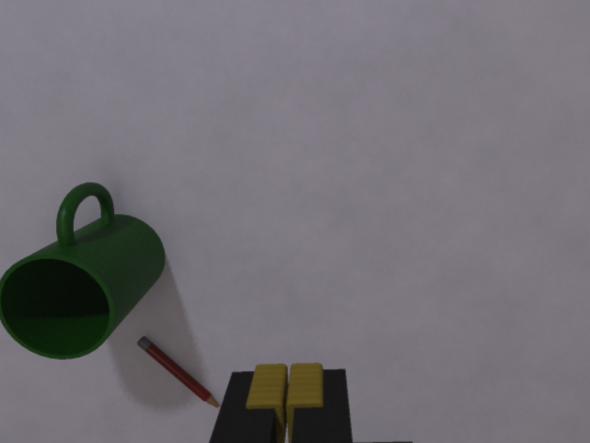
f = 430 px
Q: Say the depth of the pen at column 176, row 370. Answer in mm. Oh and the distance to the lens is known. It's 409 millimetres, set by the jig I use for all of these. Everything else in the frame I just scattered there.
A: 409 millimetres
